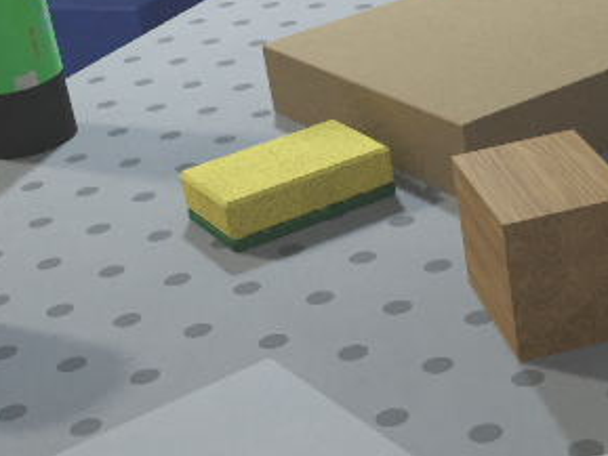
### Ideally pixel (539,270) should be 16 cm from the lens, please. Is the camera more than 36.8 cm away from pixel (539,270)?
Yes.

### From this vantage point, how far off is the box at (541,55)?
It's roughly 77.4 cm from the lens.

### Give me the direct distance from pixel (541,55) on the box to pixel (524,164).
My estimate is 18.3 cm.

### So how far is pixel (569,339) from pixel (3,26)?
About 41.6 cm, straight-line.

